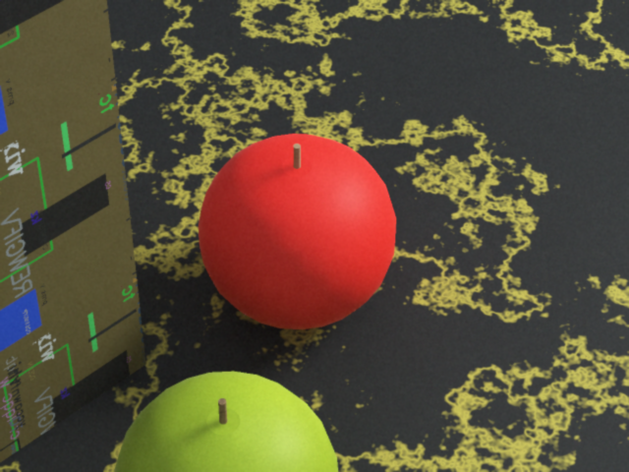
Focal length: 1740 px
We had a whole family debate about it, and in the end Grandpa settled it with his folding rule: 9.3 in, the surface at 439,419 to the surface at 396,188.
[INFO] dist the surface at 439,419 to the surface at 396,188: 9.3 in
